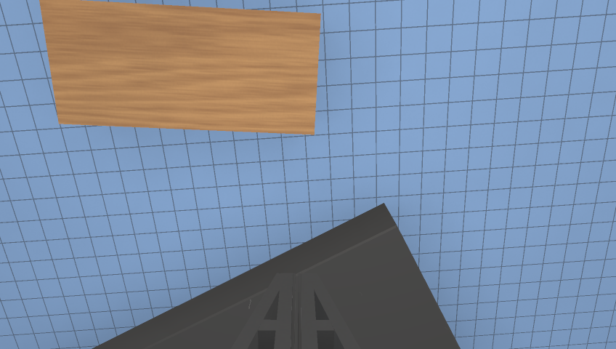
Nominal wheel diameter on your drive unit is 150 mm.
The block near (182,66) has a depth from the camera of 144 mm.
